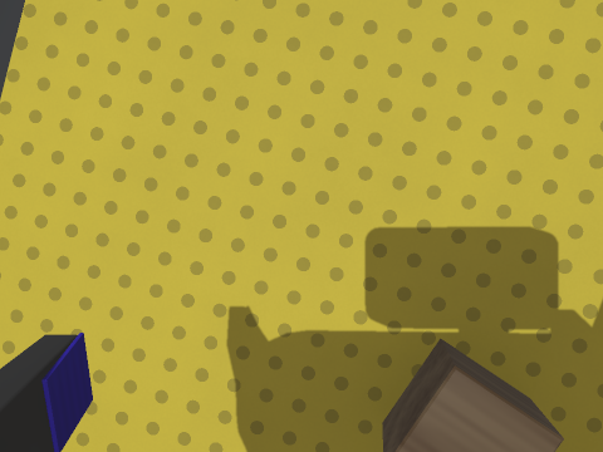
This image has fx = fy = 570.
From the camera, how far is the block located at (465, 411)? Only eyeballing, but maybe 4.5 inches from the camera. 5.8 inches
